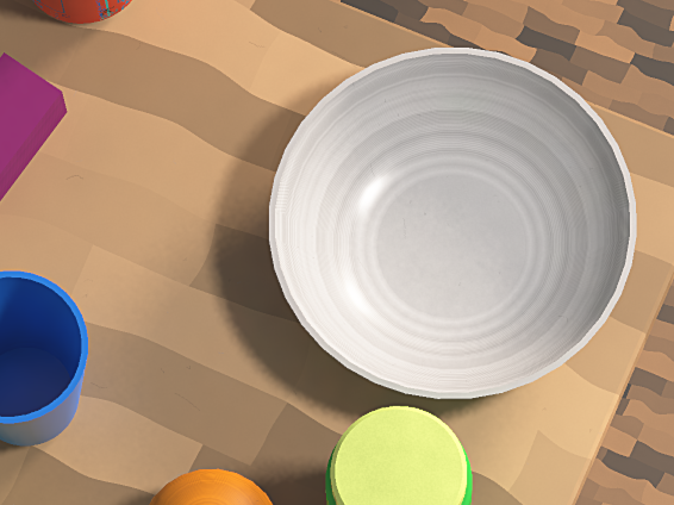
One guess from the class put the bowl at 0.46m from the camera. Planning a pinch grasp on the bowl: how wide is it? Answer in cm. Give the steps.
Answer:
Depth ≈ 193.7 cm
Opposite edges: (269, 223), (635, 223)
Size in pixels = 635 − 269 = 366 px
Focal length ≈ 4180 px
True size = depth × size in pixels ÷ focal length = 193.7 × 366 ÷ 4180 = 17.0 cm
